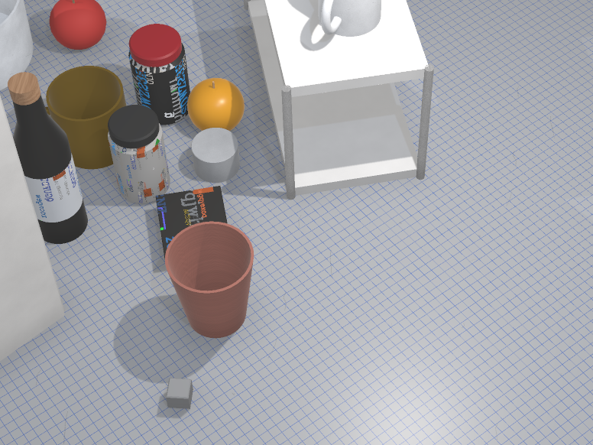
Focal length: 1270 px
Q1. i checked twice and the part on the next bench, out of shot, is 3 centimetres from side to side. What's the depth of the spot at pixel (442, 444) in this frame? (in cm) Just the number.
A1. 128

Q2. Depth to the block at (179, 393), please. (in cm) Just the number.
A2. 130

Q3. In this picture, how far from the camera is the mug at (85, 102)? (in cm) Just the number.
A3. 155

